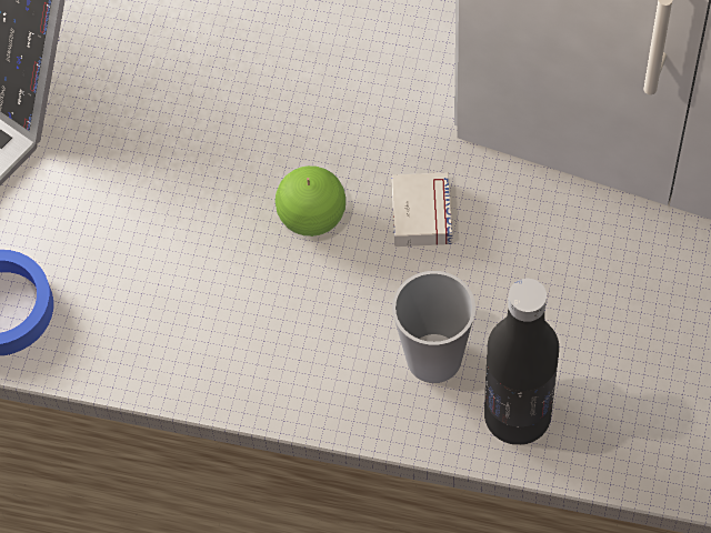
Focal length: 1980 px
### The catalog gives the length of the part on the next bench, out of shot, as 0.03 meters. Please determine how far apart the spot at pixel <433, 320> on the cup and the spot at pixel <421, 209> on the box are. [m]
About 0.12 meters.

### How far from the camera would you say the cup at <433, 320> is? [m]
That's 1.79 meters.

